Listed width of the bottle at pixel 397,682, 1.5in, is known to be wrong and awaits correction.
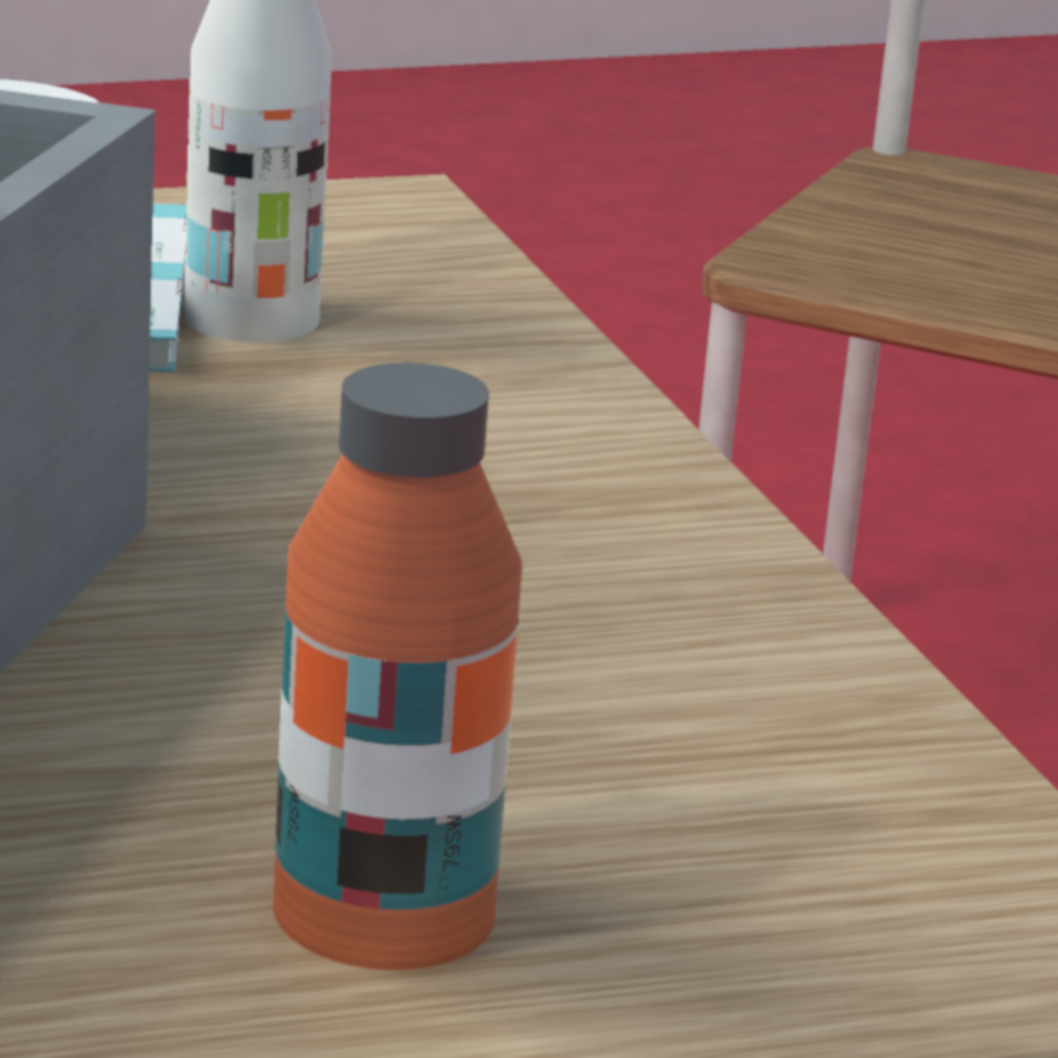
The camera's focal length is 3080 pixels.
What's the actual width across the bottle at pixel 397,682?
1.9in

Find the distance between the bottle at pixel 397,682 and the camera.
24.6in

